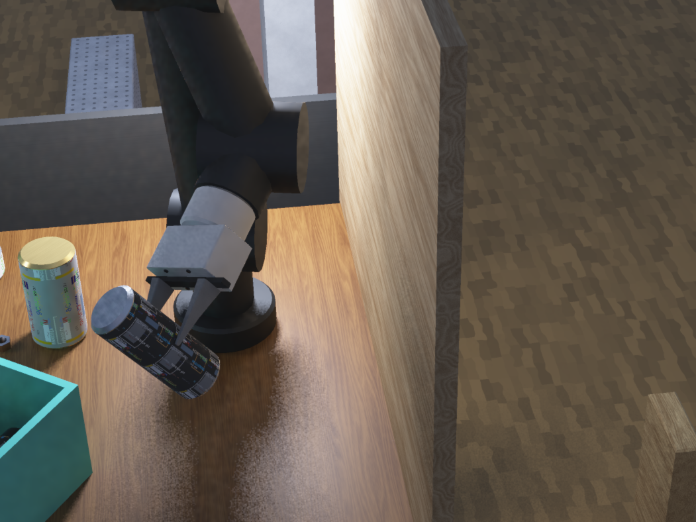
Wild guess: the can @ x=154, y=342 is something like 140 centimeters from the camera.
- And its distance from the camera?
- 132 centimeters
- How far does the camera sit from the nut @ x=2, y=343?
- 167 centimeters
